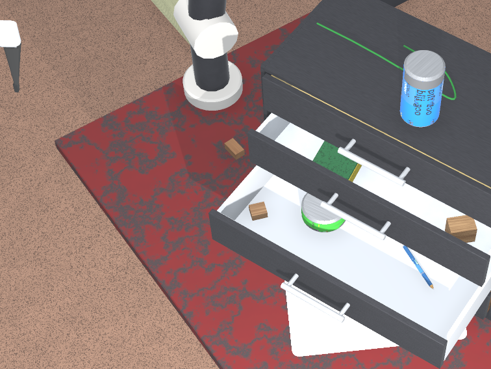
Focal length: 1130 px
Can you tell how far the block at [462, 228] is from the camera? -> approx. 1.94 m
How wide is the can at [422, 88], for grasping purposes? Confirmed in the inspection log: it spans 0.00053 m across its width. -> I think there's been a mix-up: it looks like 0.06 m, not 0.00053 m.
